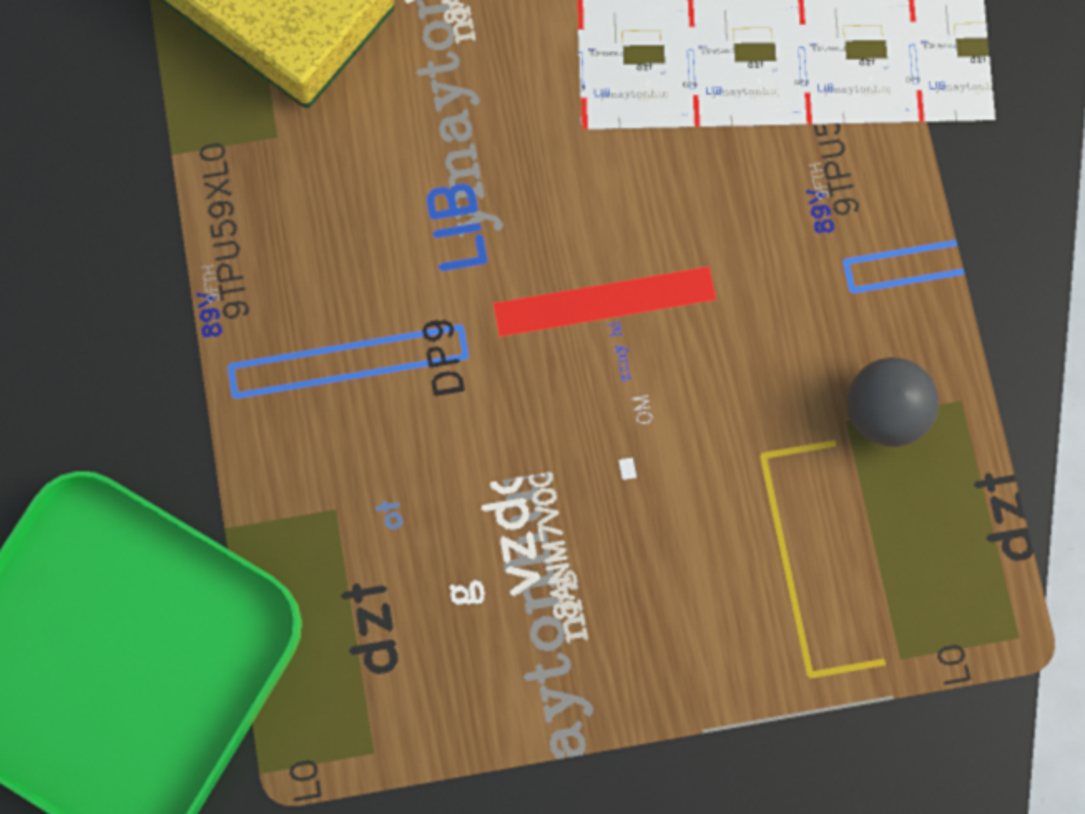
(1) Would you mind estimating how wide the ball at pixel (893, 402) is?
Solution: 4.1 centimeters
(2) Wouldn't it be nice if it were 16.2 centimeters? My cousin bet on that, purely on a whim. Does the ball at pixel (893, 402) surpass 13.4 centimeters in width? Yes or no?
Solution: No
